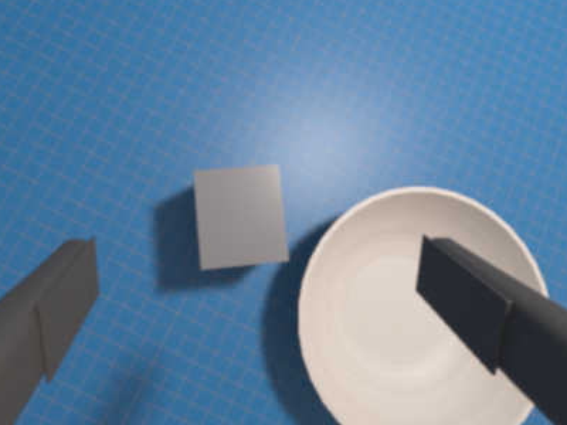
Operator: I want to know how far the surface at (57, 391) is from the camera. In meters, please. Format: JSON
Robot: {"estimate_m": 0.248}
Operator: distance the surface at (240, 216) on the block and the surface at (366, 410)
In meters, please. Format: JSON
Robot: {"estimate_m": 0.148}
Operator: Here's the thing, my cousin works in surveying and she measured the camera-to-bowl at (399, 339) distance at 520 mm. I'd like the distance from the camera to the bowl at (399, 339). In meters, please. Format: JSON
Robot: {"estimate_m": 0.52}
